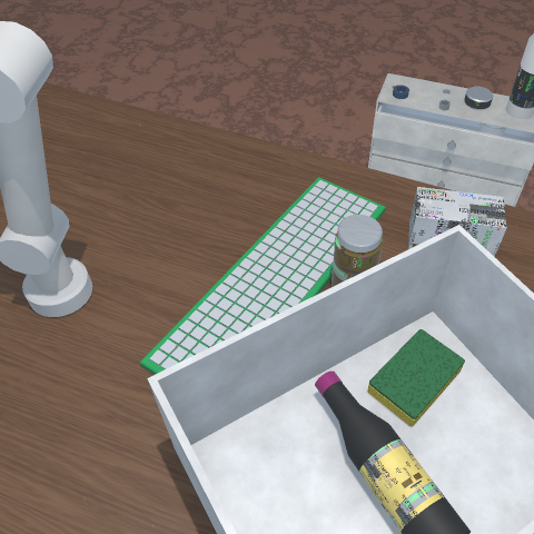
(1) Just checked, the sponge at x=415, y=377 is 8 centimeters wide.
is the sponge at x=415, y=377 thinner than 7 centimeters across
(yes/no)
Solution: No.
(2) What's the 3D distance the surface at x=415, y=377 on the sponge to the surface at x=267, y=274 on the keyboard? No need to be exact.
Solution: Approx. 28 centimeters.
